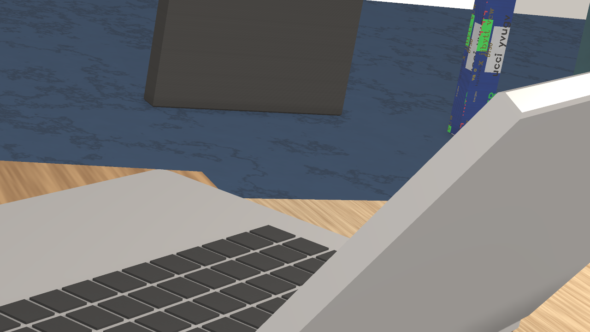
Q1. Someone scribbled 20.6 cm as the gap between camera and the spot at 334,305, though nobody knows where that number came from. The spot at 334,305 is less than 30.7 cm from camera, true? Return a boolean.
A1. False

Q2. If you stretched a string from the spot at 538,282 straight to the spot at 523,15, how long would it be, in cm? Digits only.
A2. 568.6

